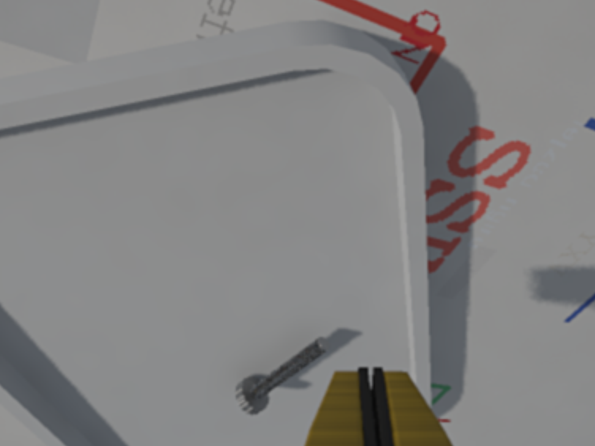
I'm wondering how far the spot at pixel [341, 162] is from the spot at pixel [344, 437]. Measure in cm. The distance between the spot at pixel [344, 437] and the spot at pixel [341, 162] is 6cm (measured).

6 cm

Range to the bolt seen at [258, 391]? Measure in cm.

18.5 cm

